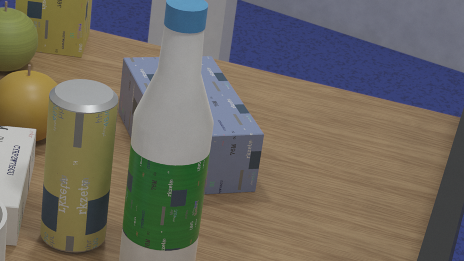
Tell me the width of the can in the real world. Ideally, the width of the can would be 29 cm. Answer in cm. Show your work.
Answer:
Depth ≈ 97.8 cm
Edge pixels: (44, 163), (111, 169)
Size in the image = √((111 - 44)² + (169 - 163)²) = 67 px
Focal length ≈ 1250 px
True size = depth × size in the image / focal length = 97.8 × 67 / 1250 = 5.2 cm
